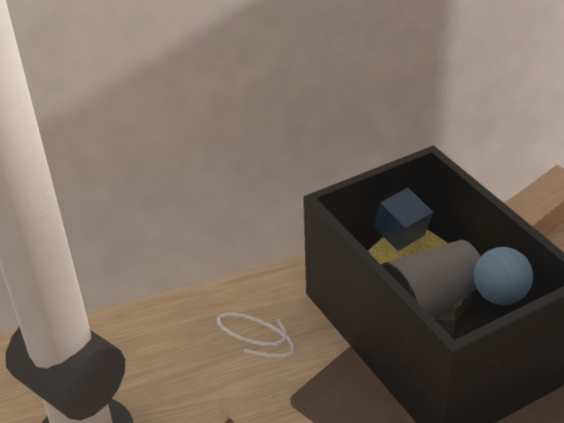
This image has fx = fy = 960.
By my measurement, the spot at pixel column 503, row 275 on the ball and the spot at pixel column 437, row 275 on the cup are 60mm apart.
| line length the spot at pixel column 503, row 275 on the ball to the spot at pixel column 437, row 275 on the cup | 60mm |
